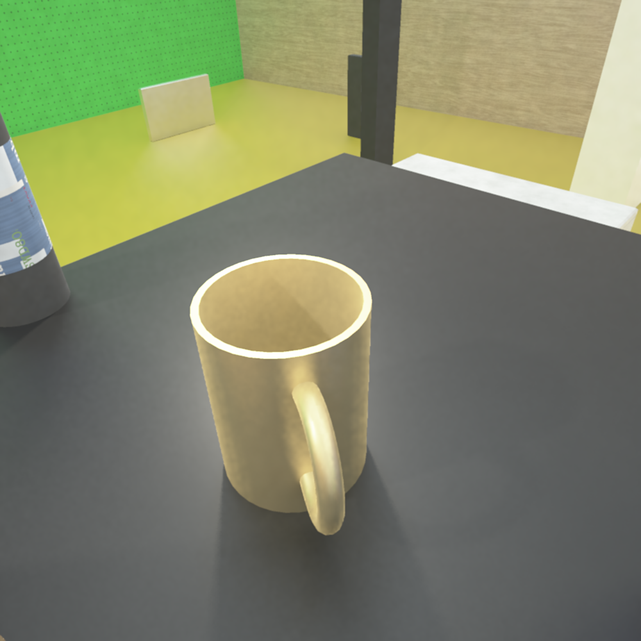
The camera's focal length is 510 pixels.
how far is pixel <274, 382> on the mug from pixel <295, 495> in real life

Approx. 69 millimeters.

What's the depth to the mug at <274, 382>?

Approx. 184 millimeters.

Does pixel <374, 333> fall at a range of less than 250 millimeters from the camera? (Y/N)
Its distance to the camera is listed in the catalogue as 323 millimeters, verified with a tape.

N.

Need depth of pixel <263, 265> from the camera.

Approx. 224 millimeters.

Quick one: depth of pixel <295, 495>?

Approx. 217 millimeters.

